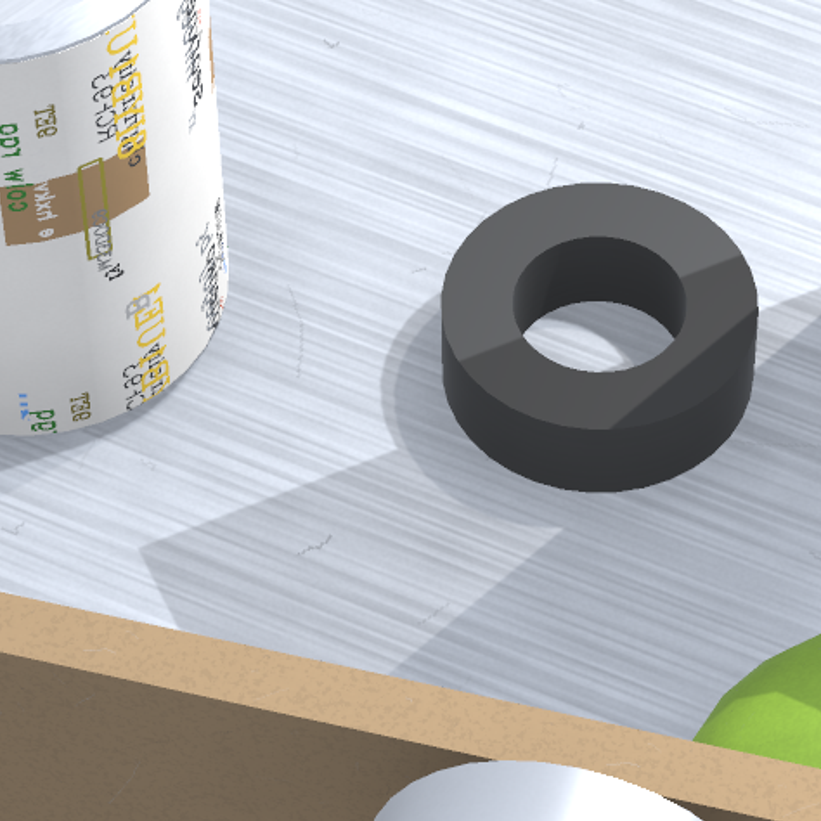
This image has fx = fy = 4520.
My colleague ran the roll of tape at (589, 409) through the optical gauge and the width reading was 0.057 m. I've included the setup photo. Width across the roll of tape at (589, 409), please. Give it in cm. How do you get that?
Real span = 5.7 cm, as given
Answer: 5.7 cm
